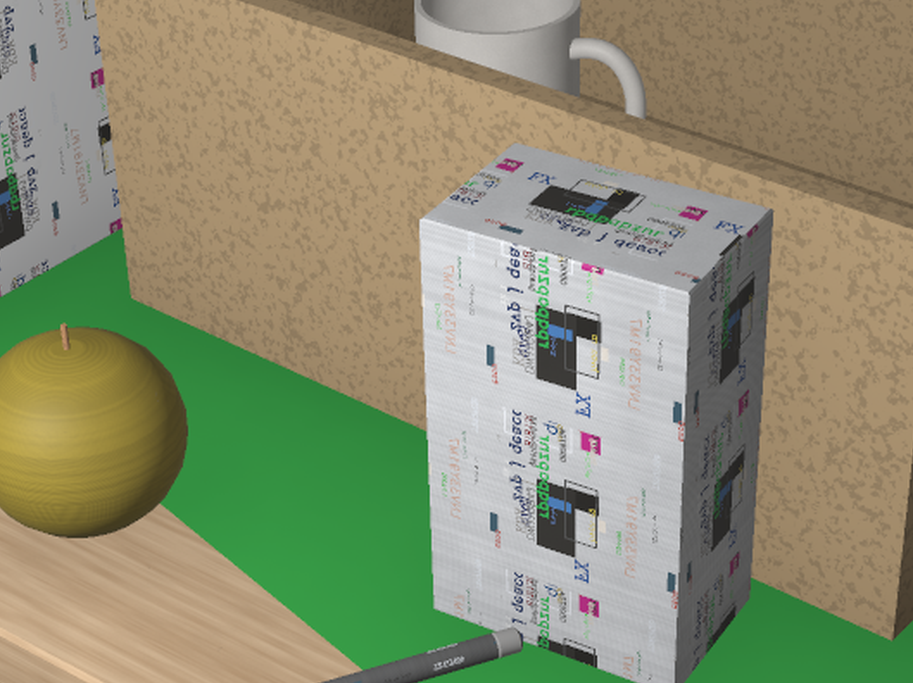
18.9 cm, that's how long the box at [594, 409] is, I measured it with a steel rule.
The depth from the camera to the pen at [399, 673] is 84.6 cm.
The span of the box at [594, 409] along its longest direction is 18.9 cm.
